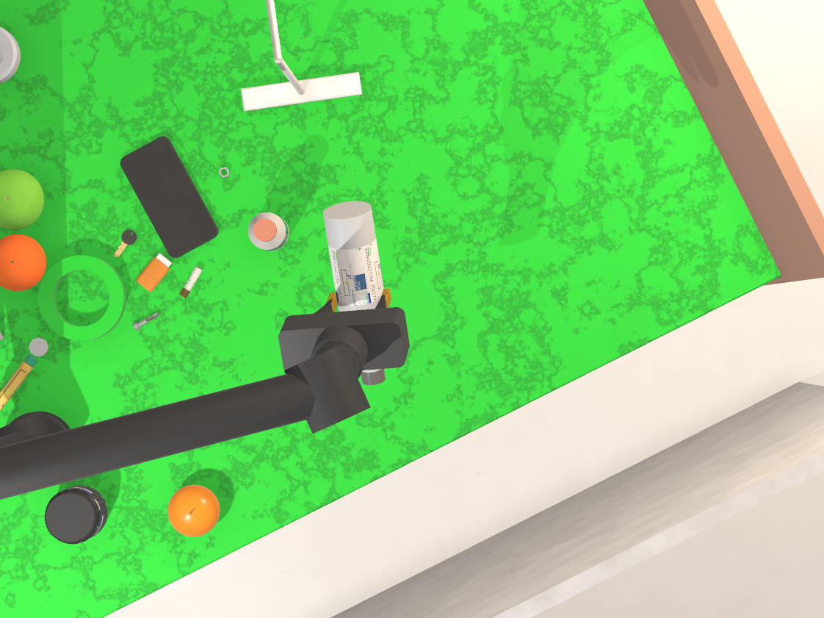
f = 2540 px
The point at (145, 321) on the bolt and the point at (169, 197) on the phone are 0.6 feet apart.
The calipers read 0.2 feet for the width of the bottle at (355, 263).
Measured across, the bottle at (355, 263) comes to 0.2 feet.
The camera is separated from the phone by 11.6 feet.
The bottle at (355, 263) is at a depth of 10.6 feet.
